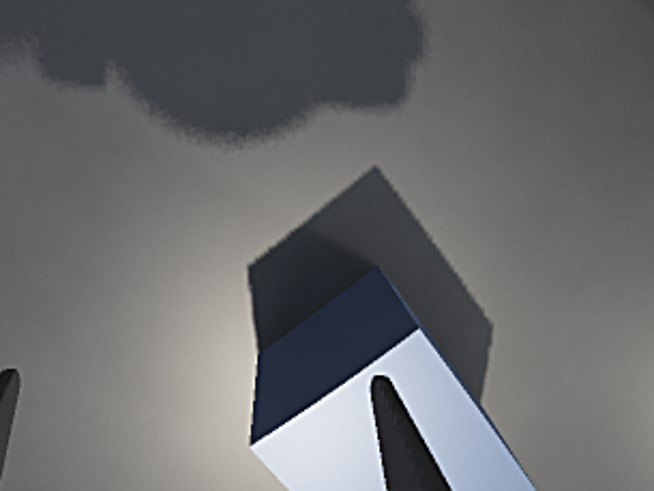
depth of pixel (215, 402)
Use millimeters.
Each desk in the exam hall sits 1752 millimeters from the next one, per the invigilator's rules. 226 millimeters
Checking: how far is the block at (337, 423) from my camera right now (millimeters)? 159 millimeters
